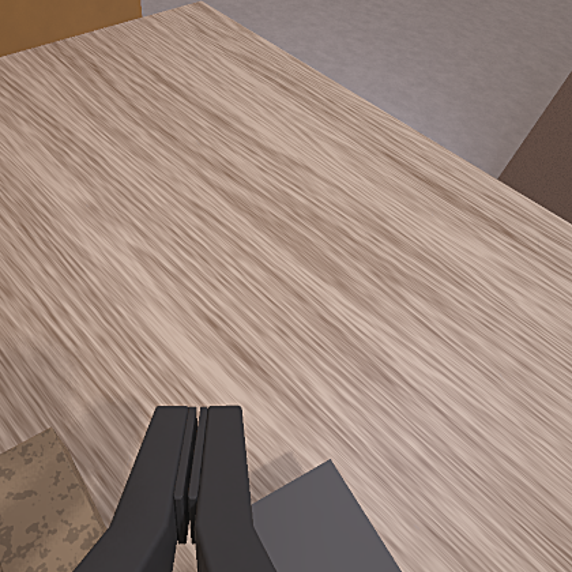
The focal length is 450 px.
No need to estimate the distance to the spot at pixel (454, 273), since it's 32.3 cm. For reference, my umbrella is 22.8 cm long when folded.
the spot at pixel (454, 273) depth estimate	32.3 cm
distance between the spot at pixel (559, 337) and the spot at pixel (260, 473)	21.3 cm
